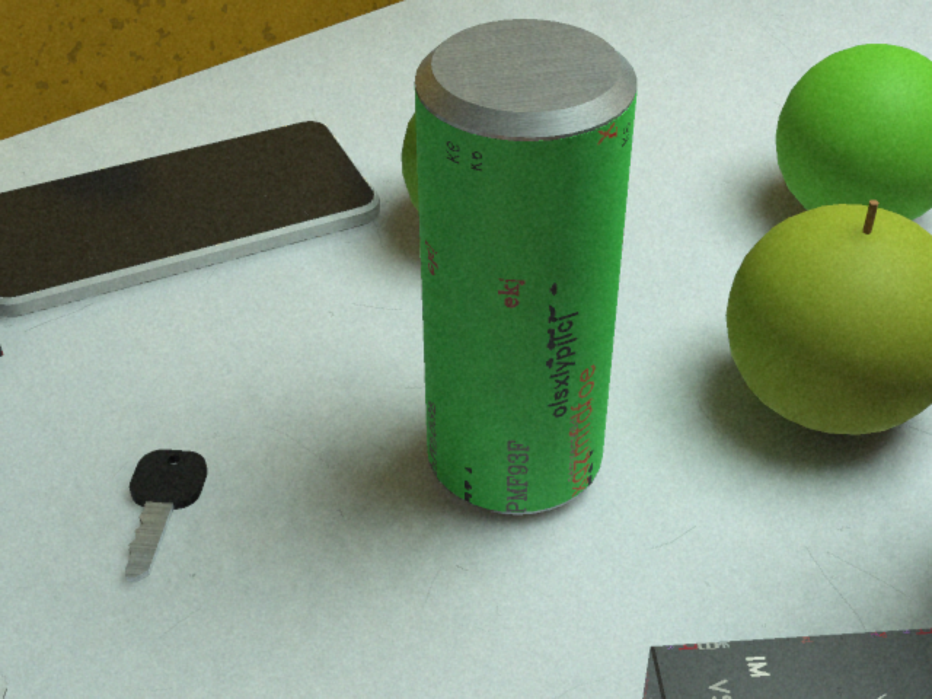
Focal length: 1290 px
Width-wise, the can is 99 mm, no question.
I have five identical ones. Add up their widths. 495 mm
